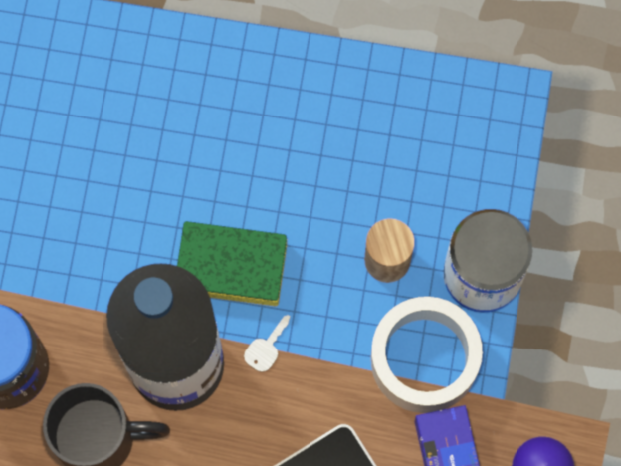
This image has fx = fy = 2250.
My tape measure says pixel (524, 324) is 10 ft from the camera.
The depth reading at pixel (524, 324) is 10 ft.
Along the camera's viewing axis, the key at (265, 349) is 6.9 ft out.
